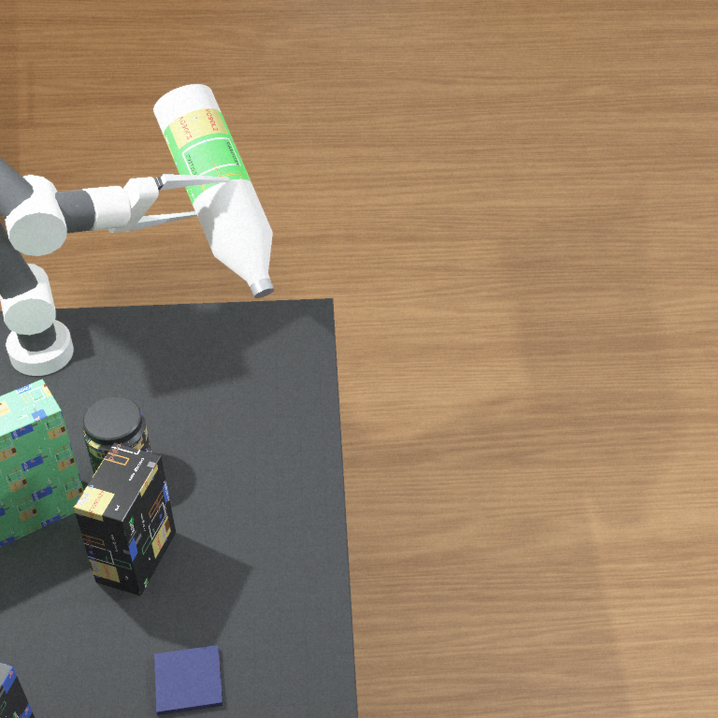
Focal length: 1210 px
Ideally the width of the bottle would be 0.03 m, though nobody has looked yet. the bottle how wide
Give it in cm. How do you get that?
Depth ~ 168.4 cm
Endpoints: (193, 204), (250, 180)
Span in pixels = sqrt((250 - 193)**2 + (204 - 180)**2) = 62 px
Physical span = depth * span in pixels / focal length = 168.4 * 62 / 1210 = 8.6 cm
